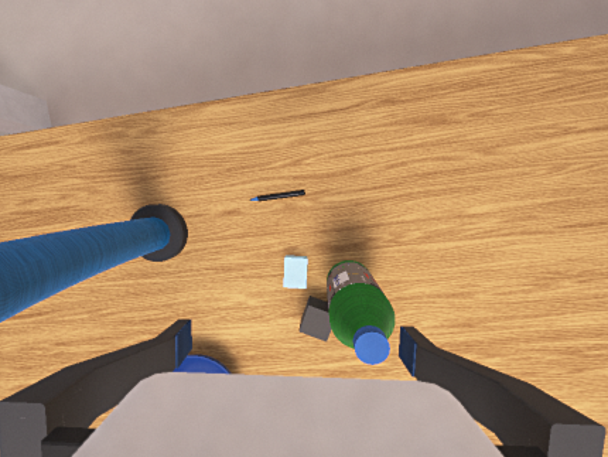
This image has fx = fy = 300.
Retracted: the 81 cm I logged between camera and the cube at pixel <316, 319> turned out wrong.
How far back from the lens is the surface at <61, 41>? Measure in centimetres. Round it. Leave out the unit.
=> 123
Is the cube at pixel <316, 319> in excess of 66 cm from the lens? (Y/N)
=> N.
